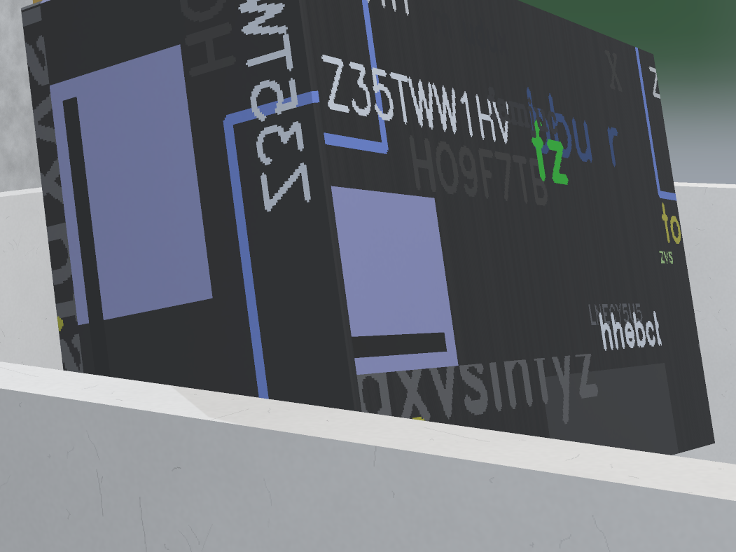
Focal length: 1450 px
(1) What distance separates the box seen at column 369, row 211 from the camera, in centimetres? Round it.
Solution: Roughly 24 cm.
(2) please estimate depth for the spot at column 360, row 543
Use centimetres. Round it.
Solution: Roughly 16 cm.
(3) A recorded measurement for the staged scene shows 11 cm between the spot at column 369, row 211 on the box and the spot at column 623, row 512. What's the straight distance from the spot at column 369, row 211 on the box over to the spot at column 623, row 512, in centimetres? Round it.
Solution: 11 cm.
